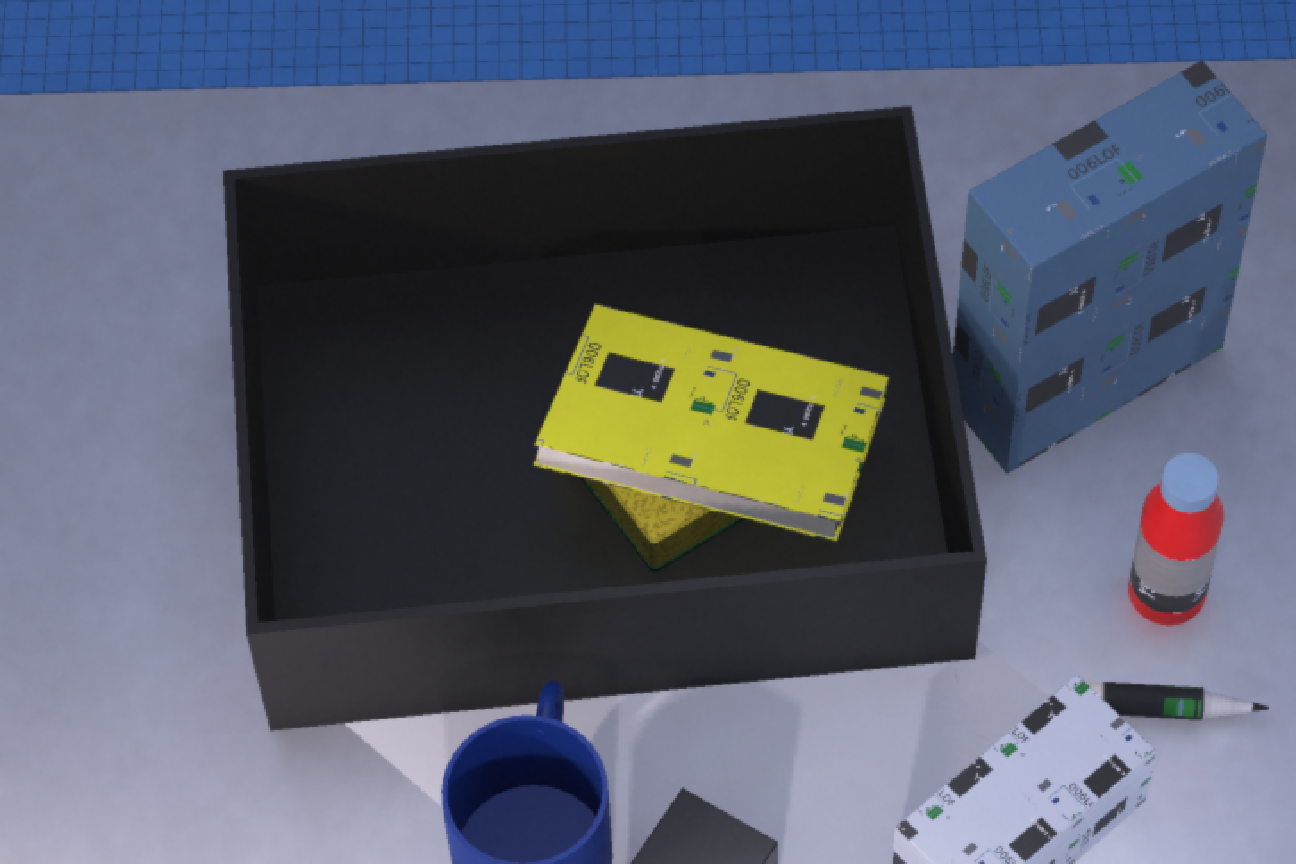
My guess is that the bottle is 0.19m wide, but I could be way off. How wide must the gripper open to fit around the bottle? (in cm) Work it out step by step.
Distance from the camera ≈ 208.9 cm
Edges: (1140, 531), (1217, 546)
Span in the image = √((1217 - 1140)² + (546 - 531)²) = 78 px
Focal length ≈ 3790 px
Actual span = distance from the camera · span in the image / focal length = 208.9 · 78 / 3790 = 4.3 cm
